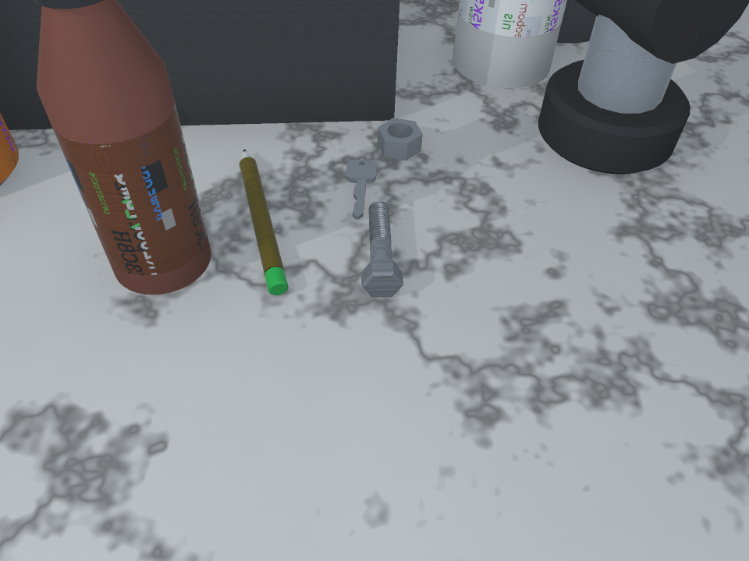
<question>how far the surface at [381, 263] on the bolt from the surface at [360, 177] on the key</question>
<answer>9 centimeters</answer>
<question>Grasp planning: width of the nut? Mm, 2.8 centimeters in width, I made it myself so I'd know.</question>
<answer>2.8 centimeters</answer>
